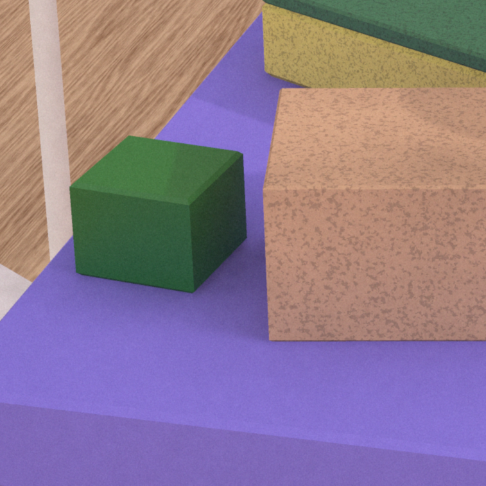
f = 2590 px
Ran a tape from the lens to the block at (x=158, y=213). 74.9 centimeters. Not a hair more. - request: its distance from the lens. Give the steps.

Distance from the camera ≈ 74.9 cm (from the question)
So the depth is 74.9 cm.
